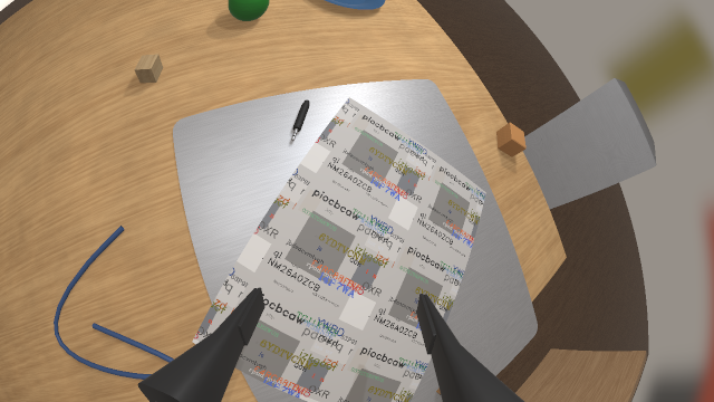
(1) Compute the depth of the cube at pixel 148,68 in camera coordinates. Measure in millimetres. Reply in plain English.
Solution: Roughly 202 millimetres.
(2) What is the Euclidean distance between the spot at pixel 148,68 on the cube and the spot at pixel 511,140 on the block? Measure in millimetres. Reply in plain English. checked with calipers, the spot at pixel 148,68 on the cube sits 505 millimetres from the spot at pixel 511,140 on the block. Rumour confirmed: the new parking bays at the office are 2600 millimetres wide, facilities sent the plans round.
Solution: It comes to 505 millimetres.
